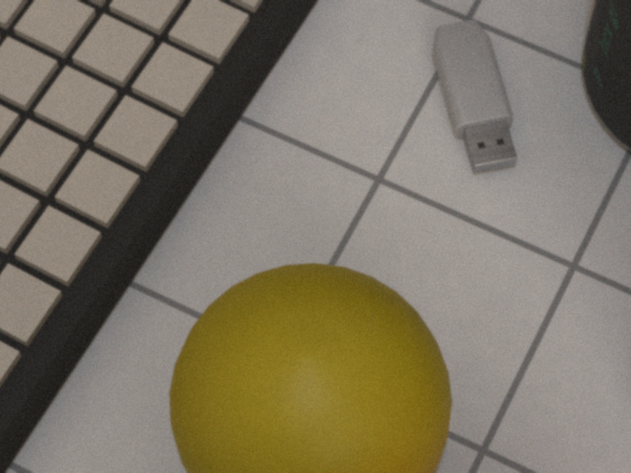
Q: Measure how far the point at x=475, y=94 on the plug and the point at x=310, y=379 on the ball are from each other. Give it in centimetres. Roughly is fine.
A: 13 cm
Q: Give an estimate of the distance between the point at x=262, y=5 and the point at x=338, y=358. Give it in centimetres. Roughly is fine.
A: 14 cm
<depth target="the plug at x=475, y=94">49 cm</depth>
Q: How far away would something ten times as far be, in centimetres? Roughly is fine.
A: 490 cm
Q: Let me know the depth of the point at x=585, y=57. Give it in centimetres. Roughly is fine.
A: 49 cm
